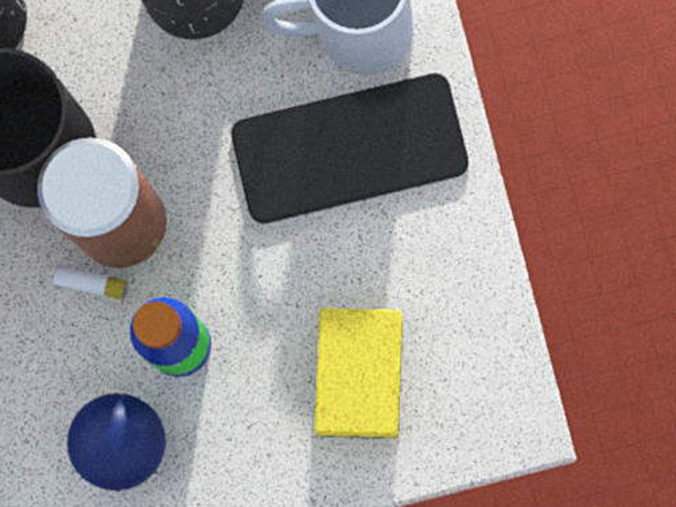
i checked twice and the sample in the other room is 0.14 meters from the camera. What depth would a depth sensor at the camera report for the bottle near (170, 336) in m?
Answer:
1.29 meters
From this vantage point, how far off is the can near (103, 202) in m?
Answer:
1.29 meters
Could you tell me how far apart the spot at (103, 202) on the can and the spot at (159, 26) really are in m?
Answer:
0.19 meters
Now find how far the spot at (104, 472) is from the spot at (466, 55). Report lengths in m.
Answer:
0.39 meters
